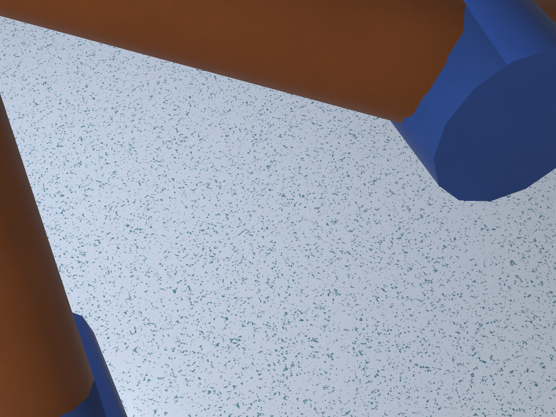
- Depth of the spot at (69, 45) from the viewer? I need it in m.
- 1.333 metres
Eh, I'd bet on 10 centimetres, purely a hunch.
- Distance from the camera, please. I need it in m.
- 1.333 metres
